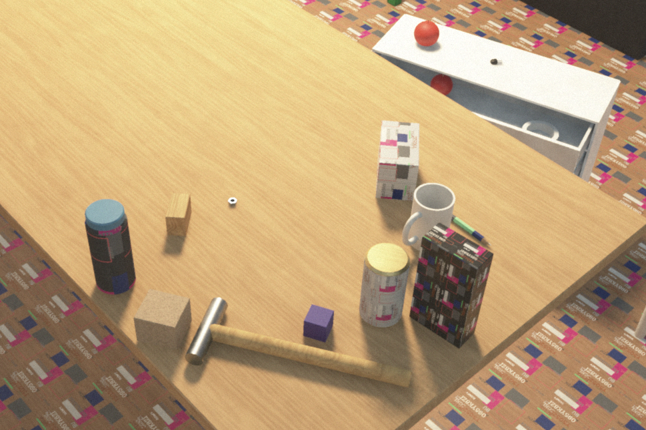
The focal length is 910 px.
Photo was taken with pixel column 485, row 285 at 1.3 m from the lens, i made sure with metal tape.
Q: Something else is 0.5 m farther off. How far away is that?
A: 1.8 m
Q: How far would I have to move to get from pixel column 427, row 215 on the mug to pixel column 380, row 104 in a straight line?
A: 0.41 m
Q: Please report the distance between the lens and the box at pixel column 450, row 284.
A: 1.29 m
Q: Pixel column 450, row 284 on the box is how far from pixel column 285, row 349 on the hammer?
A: 0.25 m
